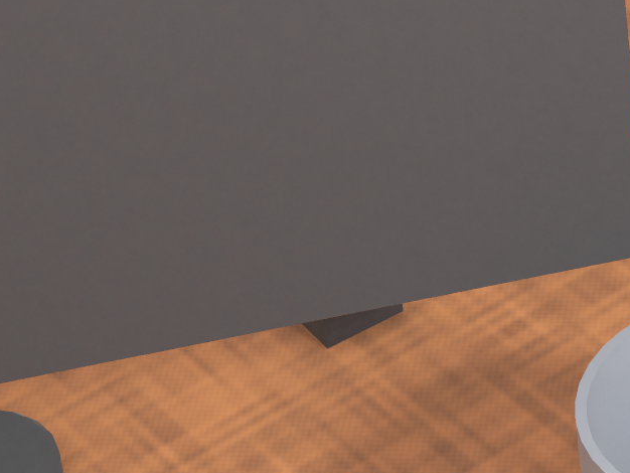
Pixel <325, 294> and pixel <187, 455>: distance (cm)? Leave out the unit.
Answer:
12.3
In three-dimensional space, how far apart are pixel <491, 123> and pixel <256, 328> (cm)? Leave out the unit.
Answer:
8.6
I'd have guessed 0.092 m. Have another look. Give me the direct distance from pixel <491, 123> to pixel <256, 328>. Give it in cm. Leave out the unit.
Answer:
8.6
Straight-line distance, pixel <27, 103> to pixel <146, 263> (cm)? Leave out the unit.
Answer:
6.1
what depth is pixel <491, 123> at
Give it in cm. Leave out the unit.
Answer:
96.3
